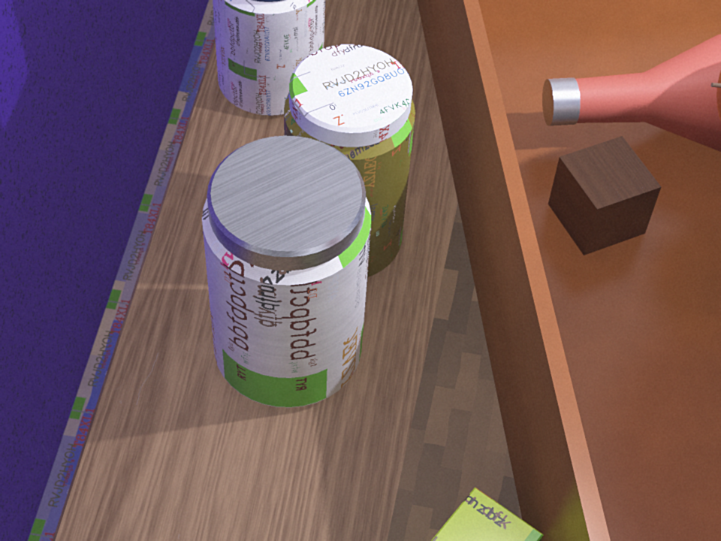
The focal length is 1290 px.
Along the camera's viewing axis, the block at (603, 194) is 77.4 cm out.
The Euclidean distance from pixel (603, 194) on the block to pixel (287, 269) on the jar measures 23.7 cm.
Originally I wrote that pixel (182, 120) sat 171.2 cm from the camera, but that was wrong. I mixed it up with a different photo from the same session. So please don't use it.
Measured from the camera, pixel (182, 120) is 175.1 cm away.
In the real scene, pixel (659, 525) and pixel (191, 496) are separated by 25.3 cm, point to point.
